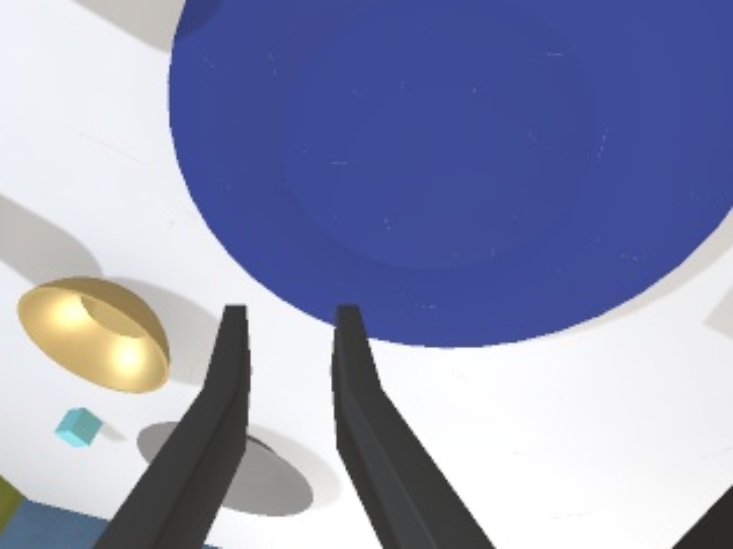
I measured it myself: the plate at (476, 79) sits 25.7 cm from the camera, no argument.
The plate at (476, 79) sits 25.7 cm from the camera.
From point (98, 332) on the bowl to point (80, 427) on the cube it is 21.9 cm.
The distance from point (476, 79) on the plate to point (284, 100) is 10 cm.
